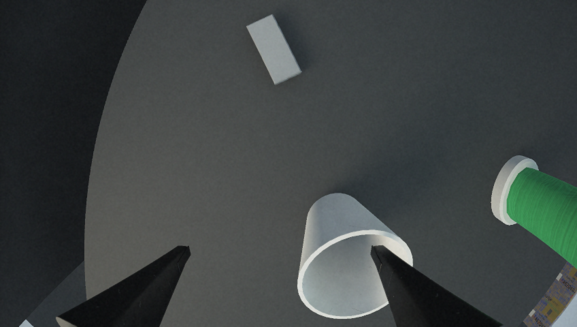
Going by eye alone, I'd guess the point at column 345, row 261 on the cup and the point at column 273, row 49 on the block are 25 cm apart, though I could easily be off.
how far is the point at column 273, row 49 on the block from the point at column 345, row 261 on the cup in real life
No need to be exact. 19 cm or so.
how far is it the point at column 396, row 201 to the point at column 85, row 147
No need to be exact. Looks like 67 cm.
